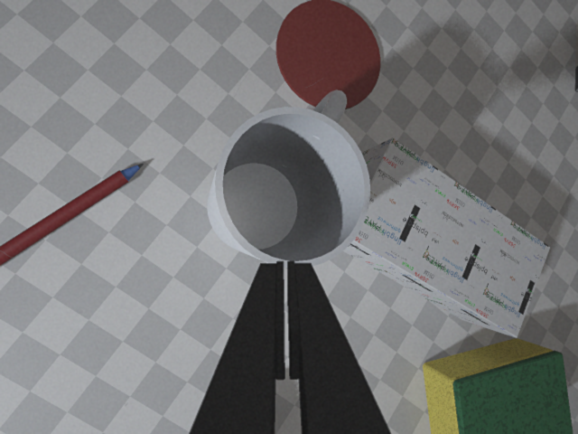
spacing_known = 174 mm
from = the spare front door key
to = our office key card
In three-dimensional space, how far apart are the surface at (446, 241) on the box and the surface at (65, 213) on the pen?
249 mm
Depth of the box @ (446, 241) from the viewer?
228 mm
